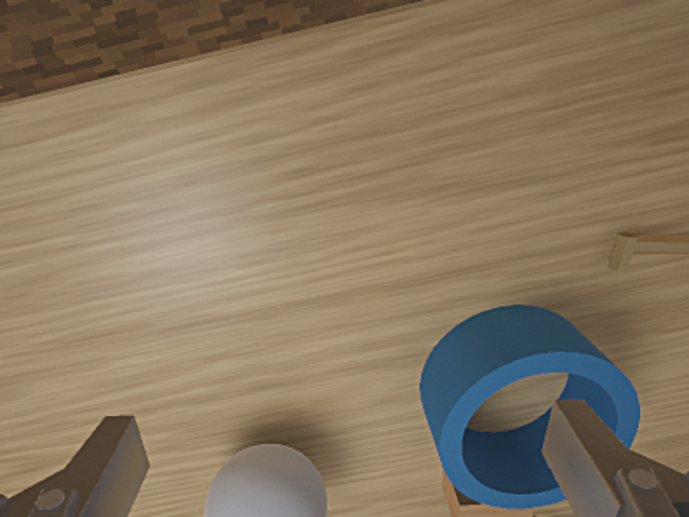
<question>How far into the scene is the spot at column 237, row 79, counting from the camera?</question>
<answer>Approximately 20.5 centimeters.</answer>
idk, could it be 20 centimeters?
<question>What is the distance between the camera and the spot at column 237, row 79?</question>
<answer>Maybe 20.5 centimeters.</answer>
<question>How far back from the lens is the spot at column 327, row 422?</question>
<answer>26.8 centimeters from the camera.</answer>
